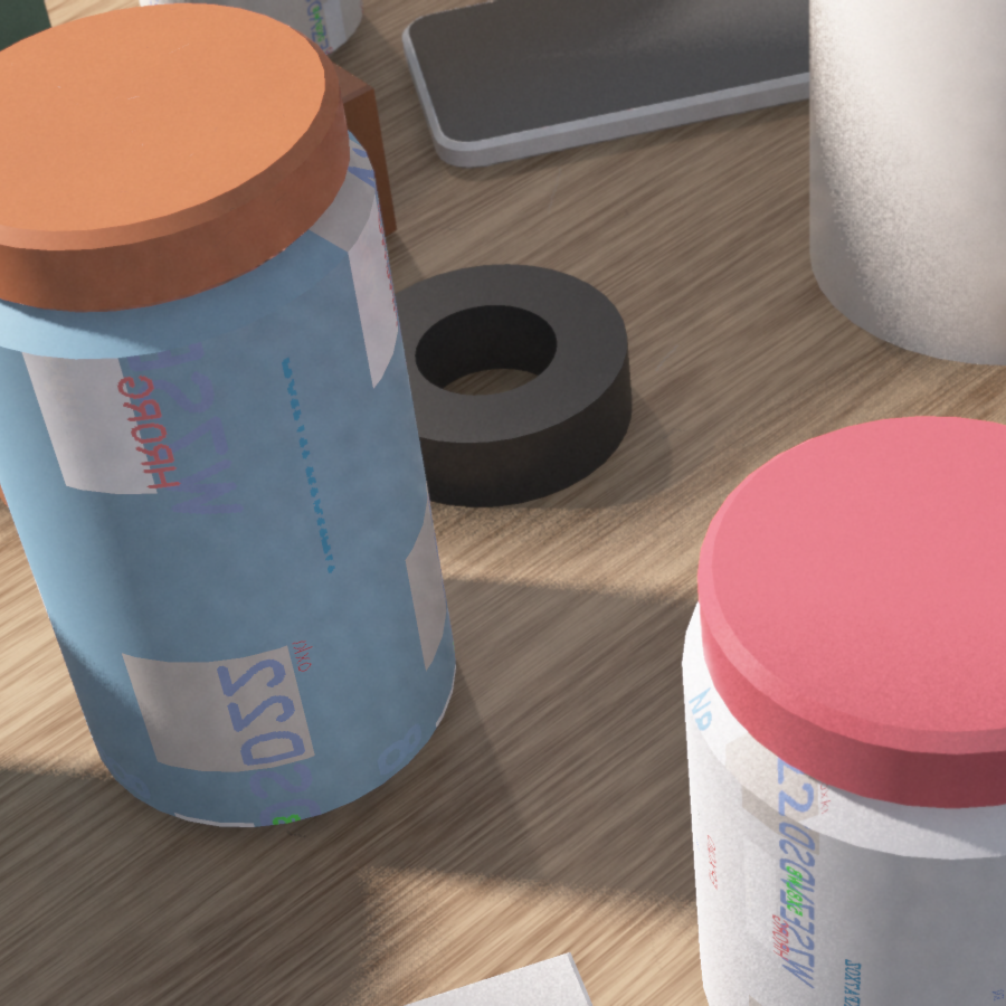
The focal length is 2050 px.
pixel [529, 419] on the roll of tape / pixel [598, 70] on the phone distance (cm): 15.7
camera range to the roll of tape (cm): 43.8
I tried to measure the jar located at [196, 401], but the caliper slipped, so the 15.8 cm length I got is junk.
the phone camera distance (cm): 55.7
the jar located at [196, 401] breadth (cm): 7.1
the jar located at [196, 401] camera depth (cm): 31.5
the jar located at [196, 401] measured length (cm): 14.9
